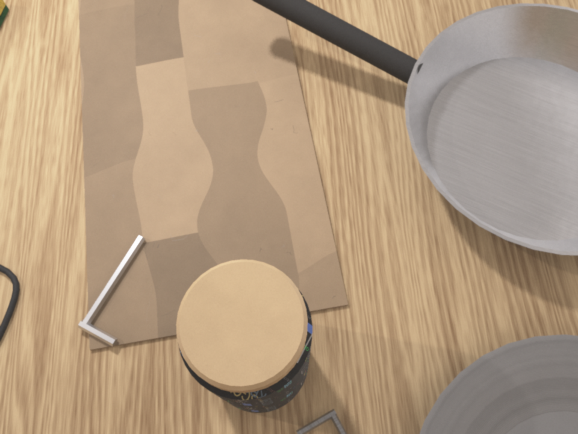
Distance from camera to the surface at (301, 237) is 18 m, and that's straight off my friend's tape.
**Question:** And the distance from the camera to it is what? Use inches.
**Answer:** I think there's been a mix-up: it looks like 18 in, not 18 m.

